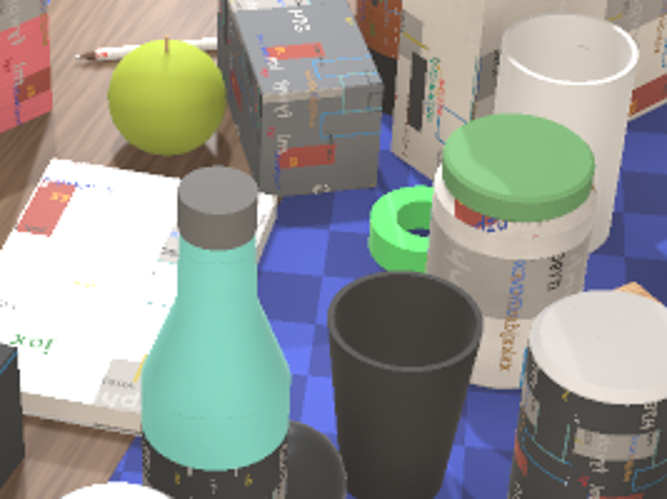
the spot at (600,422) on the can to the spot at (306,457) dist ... 0.131 m
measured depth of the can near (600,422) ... 0.874 m
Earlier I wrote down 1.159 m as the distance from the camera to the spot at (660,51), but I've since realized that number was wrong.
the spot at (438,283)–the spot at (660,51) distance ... 0.326 m
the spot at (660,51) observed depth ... 1.201 m
